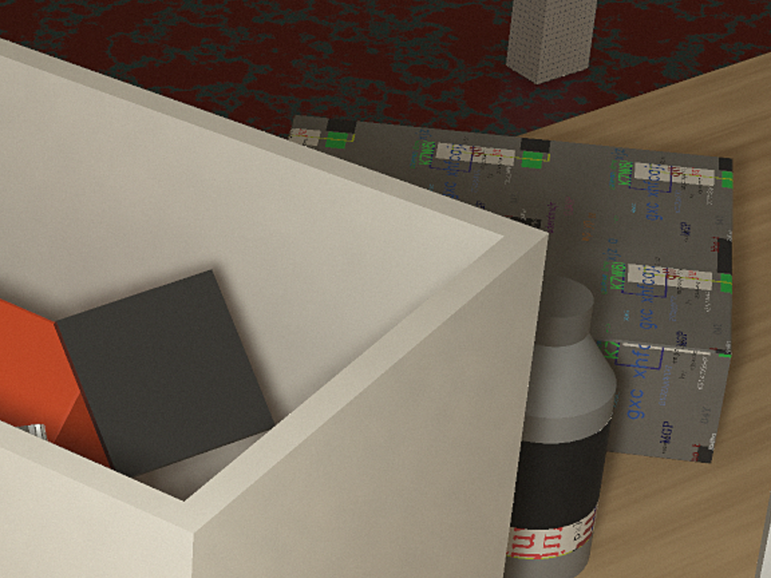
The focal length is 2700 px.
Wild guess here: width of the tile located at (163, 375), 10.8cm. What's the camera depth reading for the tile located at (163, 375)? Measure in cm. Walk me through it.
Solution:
Real size: about 5.7 cm
Edge pixels: (85, 406), (241, 344)
Apparent size = sqrt((241 - 85)^2 + (406 - 344)^2) = 168 px
Distance = focal length * real size / apparent size = 2700 * 5.7 / 168 = 91.6 cm
